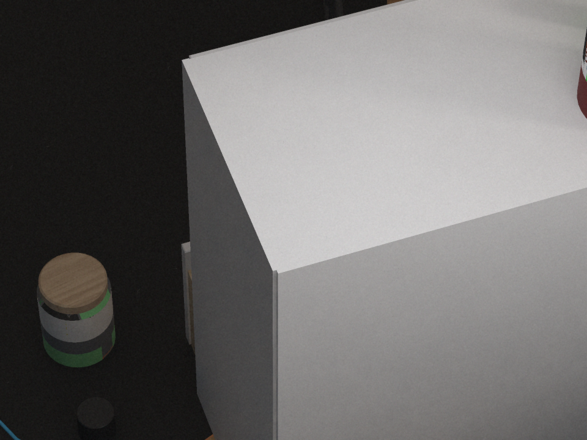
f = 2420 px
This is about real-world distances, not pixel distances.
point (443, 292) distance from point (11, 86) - 0.86 meters
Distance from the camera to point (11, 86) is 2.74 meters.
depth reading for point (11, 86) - 2.74 meters
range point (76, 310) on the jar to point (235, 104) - 0.45 meters
